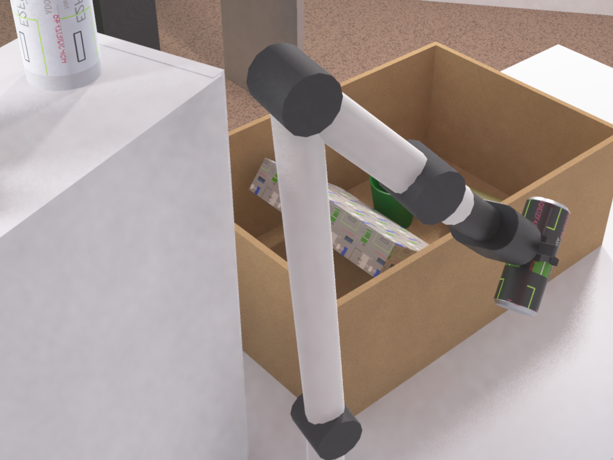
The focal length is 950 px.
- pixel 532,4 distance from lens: 4366 millimetres
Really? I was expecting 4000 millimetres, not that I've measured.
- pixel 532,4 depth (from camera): 4366 millimetres
